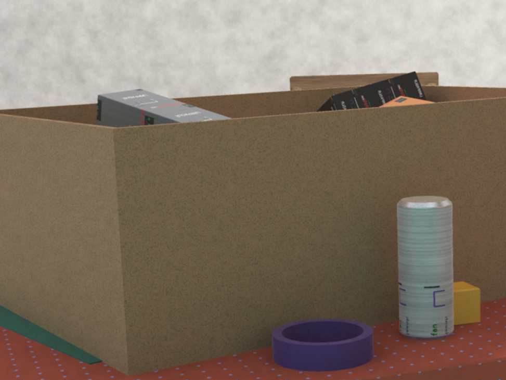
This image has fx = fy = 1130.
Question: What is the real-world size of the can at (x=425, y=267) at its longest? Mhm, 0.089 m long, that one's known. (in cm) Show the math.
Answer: Actual size ≈ 8.9 cm (your figure)
There's nothing to calculate: the length is 8.9 cm.
